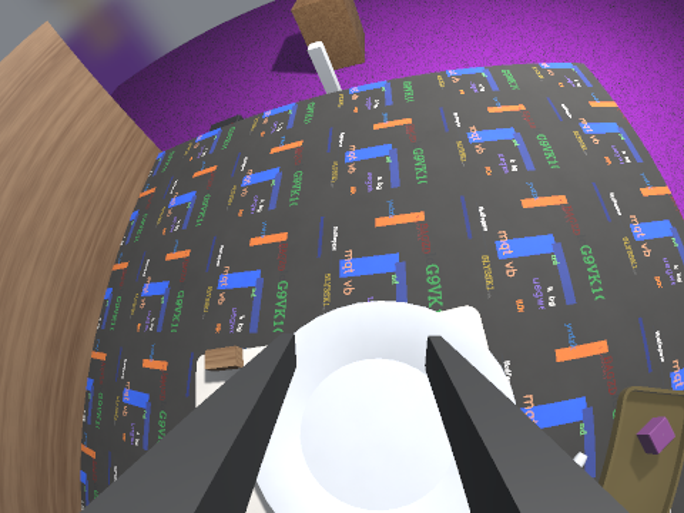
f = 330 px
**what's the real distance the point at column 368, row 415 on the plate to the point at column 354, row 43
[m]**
1.849 metres

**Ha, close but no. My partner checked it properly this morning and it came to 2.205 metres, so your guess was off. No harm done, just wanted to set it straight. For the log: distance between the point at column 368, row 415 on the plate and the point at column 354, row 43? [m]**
2.205 metres

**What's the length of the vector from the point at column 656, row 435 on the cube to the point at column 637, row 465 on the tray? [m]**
0.047 metres

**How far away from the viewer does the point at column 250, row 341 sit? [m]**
0.431 metres

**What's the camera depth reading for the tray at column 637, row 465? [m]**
0.195 metres

